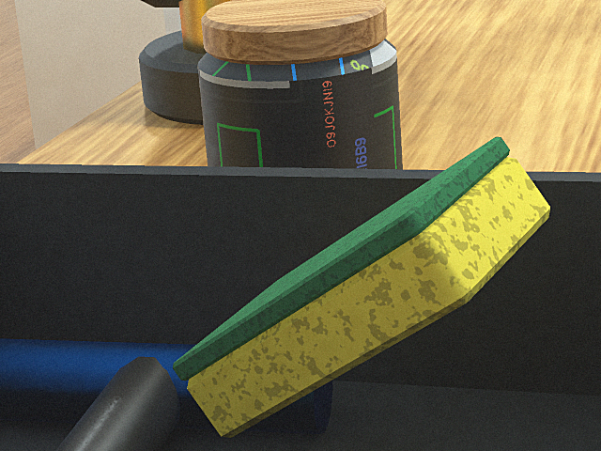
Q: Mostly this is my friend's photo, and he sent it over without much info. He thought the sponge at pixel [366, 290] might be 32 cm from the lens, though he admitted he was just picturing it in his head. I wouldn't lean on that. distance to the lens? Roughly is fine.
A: 35 cm
